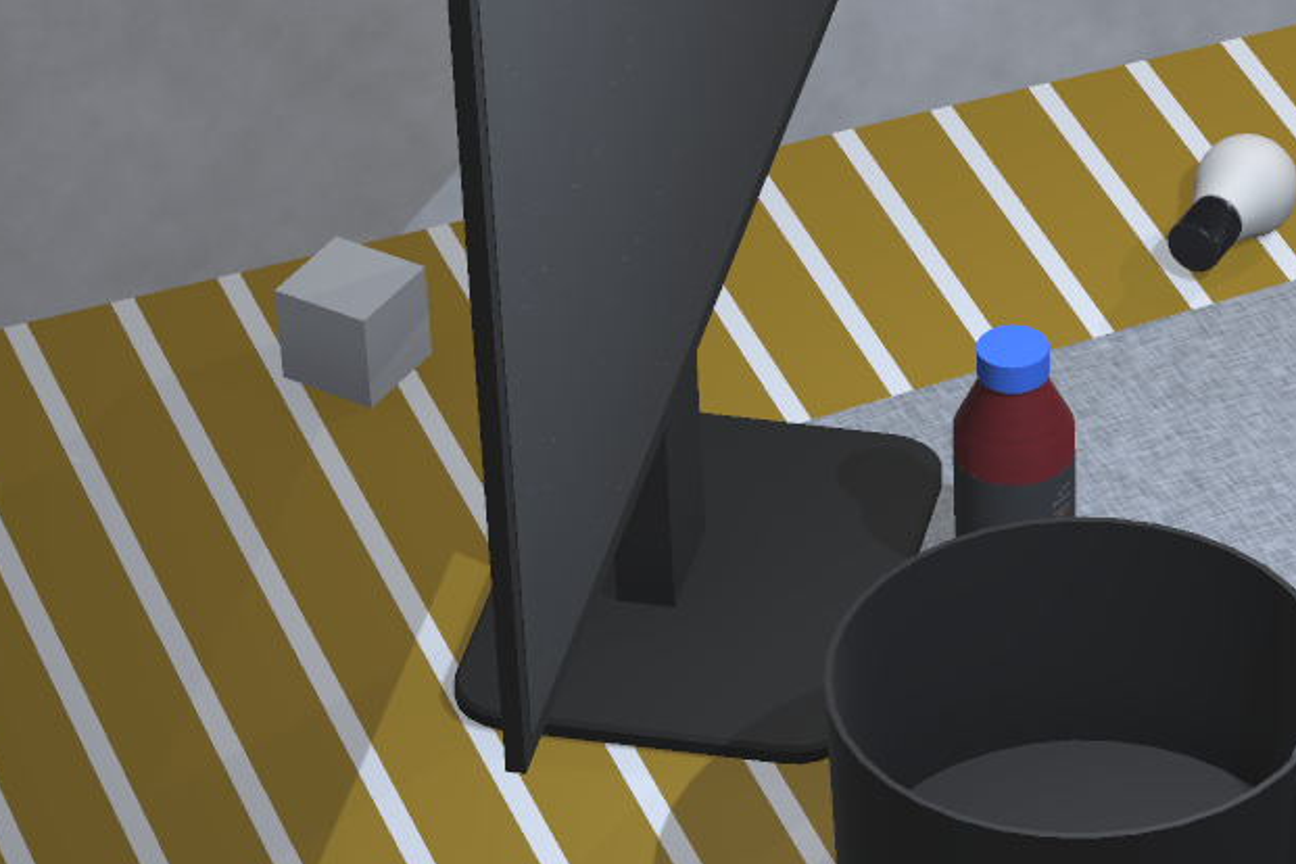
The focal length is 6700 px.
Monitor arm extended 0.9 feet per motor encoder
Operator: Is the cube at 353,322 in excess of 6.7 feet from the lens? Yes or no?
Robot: Yes
